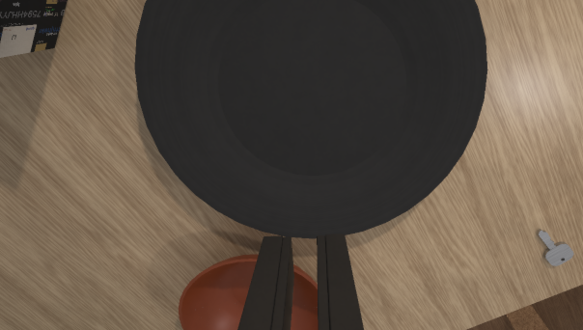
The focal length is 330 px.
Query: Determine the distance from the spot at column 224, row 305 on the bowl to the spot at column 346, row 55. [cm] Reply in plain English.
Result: Approximately 29.2 cm.
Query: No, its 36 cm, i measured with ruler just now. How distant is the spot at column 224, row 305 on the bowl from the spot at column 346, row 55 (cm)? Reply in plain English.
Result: It's 36 cm.
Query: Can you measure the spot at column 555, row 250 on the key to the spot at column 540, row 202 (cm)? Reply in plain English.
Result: Straight line: 7.8 cm.
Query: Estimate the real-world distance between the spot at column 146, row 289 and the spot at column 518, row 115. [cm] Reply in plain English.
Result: It comes to 50.8 cm.
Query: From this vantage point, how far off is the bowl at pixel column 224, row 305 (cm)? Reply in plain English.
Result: Depth: 46.9 cm.
